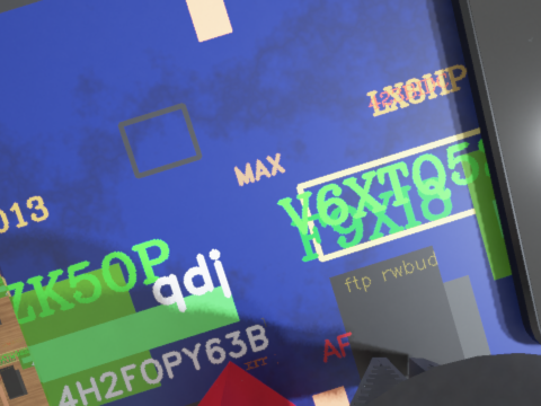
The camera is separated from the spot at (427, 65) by 0.14 metres.
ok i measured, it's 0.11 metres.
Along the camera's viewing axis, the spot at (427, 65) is 0.11 metres out.
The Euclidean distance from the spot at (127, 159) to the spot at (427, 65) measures 0.07 metres.
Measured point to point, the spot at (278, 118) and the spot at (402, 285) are 0.05 metres apart.
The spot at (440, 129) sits 0.11 metres from the camera.
